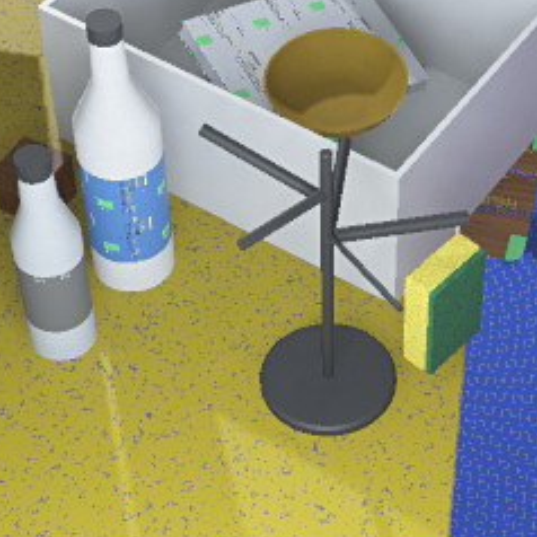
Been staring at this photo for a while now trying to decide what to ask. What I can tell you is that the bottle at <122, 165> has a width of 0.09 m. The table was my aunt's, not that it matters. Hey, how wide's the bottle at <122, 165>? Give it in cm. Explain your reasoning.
True size = 9.0 cm (given)
Answer: 9.0 cm
